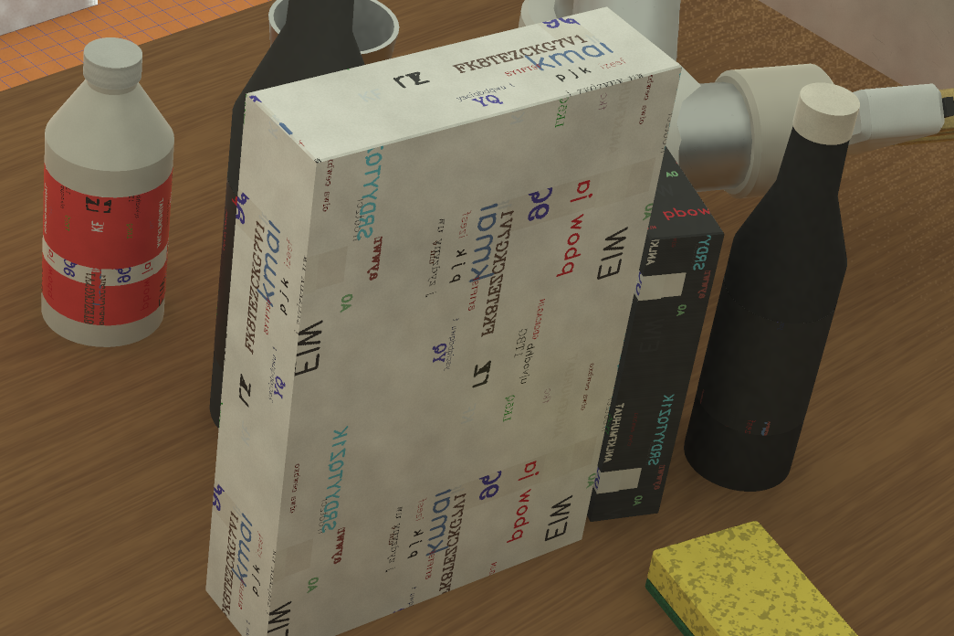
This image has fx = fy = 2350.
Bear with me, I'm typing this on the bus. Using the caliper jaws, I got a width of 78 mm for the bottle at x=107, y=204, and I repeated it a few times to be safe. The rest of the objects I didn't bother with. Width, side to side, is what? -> 78 mm
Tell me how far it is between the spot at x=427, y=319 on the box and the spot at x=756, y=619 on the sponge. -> 283 mm
